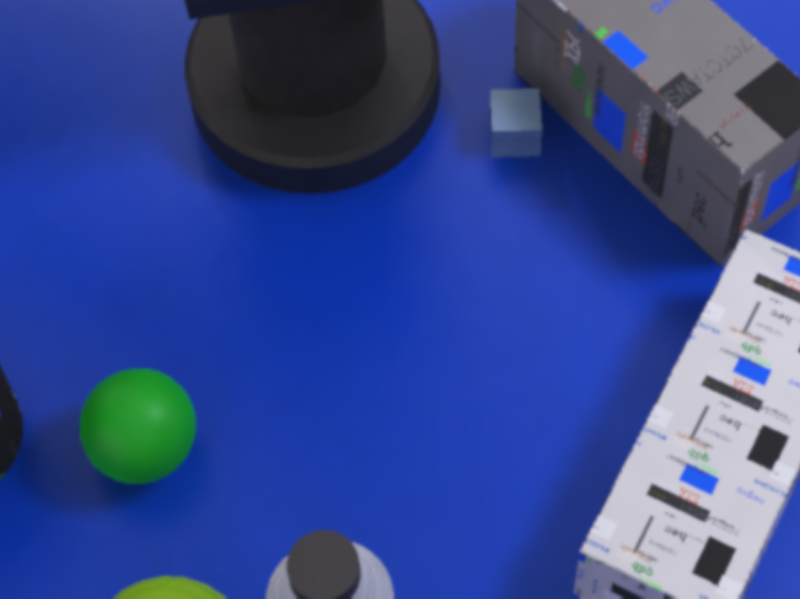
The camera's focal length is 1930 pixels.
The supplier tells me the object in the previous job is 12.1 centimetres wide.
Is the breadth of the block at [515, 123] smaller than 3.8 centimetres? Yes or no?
yes

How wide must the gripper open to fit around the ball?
5.5 centimetres

